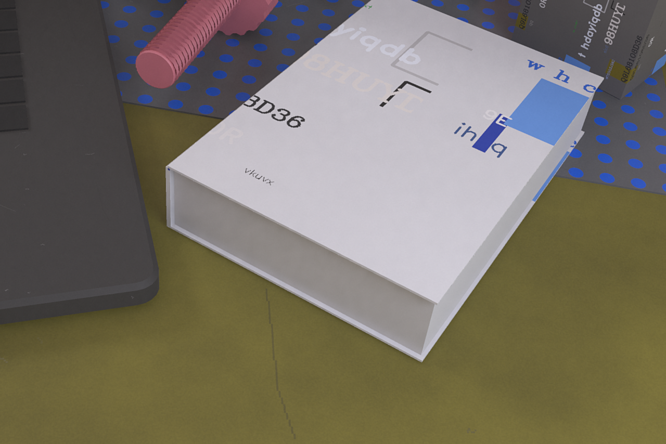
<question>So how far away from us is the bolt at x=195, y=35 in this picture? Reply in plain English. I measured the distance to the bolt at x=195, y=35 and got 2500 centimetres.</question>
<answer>I think there's been a mix-up: it looks like 44 centimetres, not 2500 centimetres.</answer>
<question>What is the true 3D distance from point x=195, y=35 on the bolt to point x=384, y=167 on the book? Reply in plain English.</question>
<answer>approx 12 centimetres</answer>
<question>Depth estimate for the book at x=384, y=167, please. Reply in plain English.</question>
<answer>That's 38.1 centimetres.</answer>
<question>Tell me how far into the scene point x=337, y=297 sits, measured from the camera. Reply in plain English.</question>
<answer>Point x=337, y=297 sits about 36.2 centimetres away.</answer>
